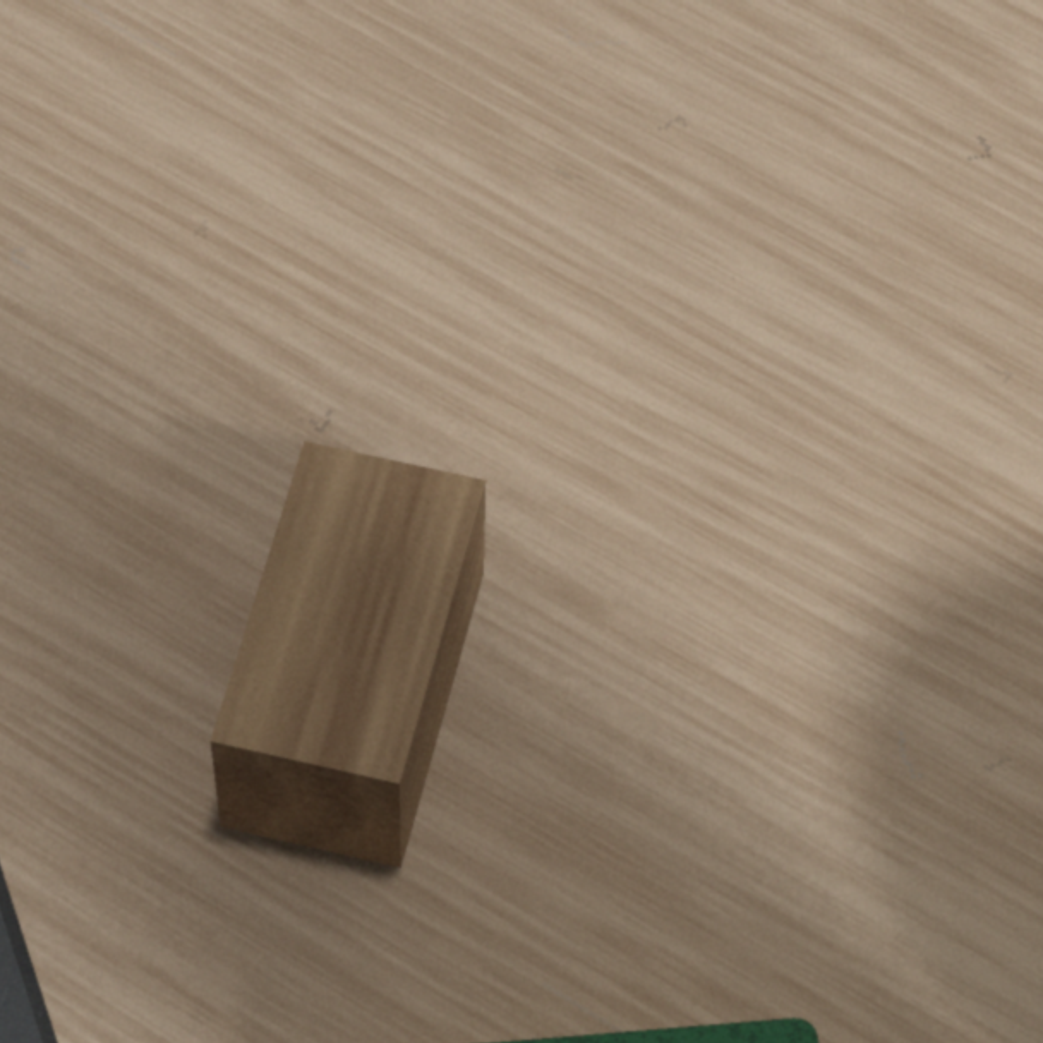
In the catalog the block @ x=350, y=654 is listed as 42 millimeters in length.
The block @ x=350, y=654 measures 24 millimeters across.
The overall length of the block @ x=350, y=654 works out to 42 millimeters.
